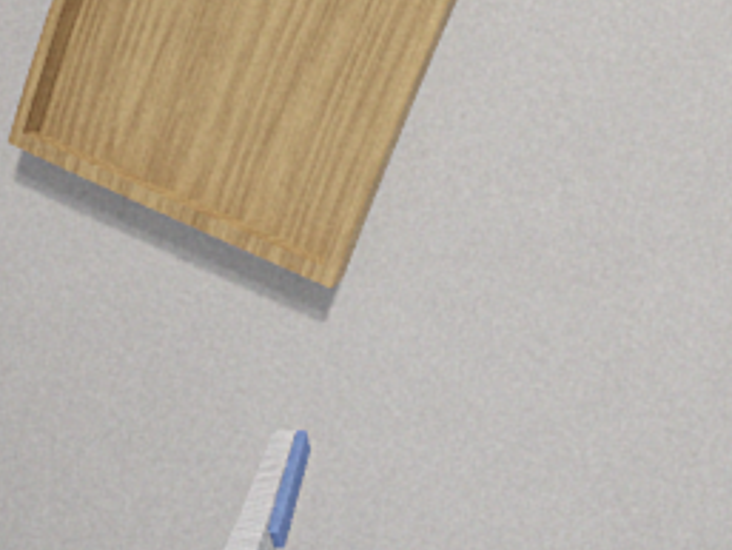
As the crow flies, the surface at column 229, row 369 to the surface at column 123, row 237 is 5.7cm.
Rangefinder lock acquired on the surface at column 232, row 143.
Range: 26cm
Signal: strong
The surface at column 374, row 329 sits 26.4cm from the camera.
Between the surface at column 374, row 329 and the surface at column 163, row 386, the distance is 7.7cm.
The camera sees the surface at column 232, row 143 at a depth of 26cm.
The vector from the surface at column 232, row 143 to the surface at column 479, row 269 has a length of 8.5cm.
